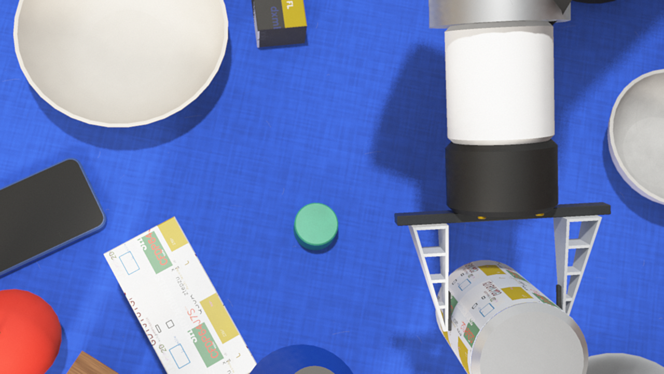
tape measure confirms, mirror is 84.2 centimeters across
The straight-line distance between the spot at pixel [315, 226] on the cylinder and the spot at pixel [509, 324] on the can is 28.8 centimeters.
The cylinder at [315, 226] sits 75.7 centimeters from the camera.
